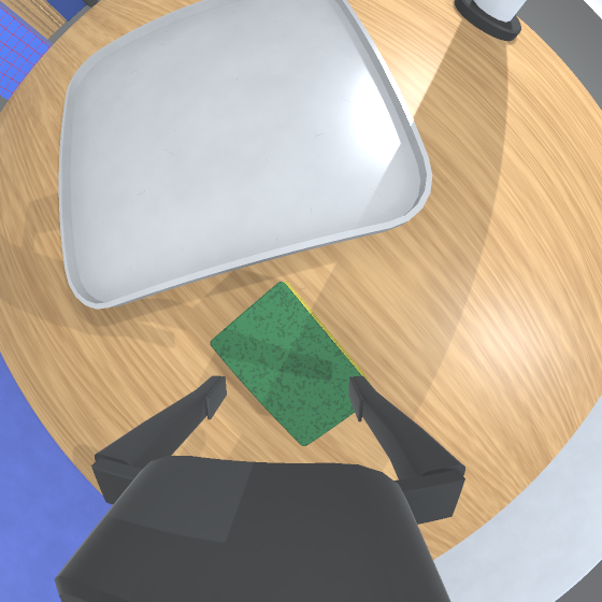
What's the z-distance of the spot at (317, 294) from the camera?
208 millimetres
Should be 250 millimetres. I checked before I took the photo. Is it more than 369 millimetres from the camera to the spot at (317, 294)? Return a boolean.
false
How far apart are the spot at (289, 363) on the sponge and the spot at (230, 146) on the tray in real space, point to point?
204 millimetres
